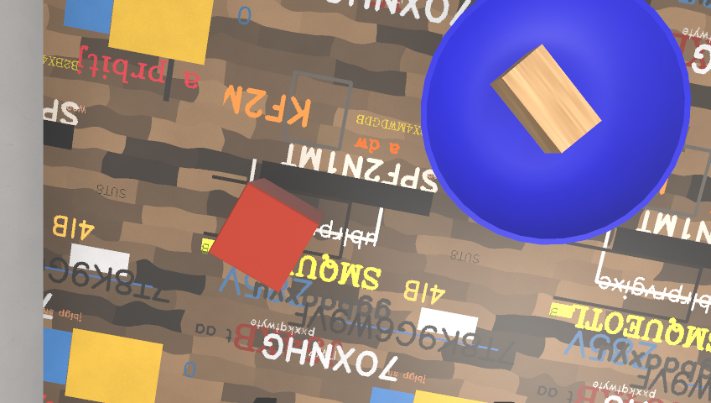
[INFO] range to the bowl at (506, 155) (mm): 247
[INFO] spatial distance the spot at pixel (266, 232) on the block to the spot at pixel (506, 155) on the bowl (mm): 136
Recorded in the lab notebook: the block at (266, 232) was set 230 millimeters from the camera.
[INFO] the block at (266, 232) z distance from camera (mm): 230
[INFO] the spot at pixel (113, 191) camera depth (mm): 270
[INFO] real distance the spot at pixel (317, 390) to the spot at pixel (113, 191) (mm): 175
